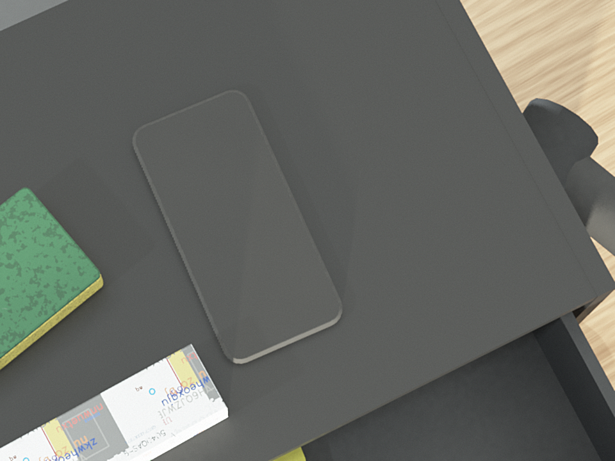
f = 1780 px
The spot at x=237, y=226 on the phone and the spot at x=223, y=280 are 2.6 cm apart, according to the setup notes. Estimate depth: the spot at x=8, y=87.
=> Roughly 82.6 cm
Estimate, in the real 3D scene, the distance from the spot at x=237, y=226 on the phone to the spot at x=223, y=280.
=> 2.6 cm
